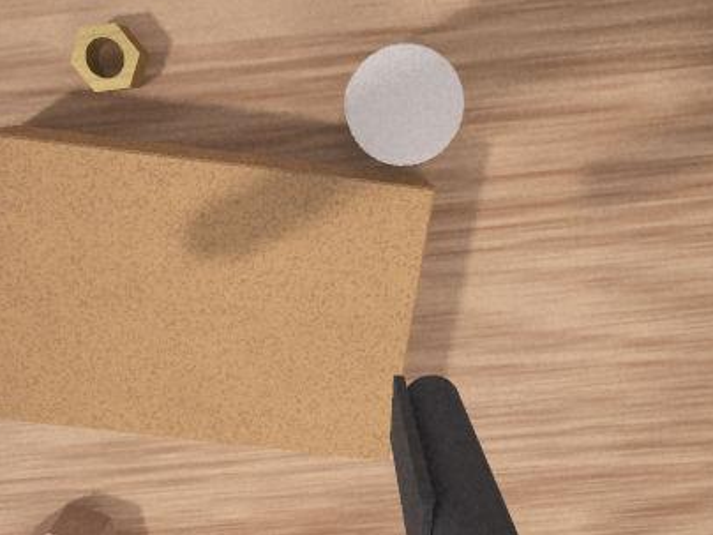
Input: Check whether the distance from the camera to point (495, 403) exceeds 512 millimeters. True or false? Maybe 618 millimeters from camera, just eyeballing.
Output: False
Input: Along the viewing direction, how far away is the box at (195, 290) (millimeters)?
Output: 176 millimeters
